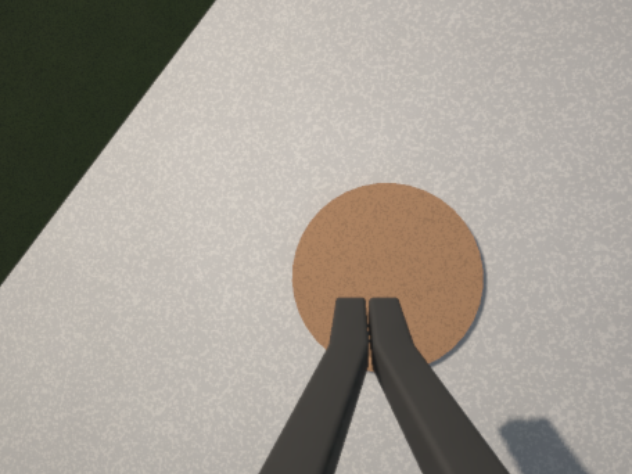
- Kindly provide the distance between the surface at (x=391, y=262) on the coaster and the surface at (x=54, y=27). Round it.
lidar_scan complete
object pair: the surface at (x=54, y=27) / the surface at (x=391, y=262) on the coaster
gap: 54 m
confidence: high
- I think there's been a mix-up: it looks like 54 centimeters, not 54 m.
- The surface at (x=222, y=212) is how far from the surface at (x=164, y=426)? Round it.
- 13 centimeters
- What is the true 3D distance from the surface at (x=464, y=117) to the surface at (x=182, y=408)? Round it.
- 23 centimeters
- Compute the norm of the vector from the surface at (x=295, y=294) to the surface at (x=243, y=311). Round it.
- 3 centimeters
